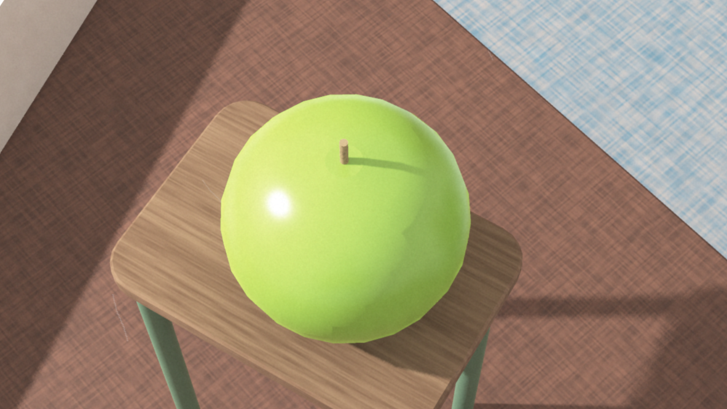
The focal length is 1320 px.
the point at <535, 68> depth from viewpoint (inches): 65.1
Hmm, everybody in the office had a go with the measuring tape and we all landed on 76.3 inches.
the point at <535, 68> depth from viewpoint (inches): 76.3
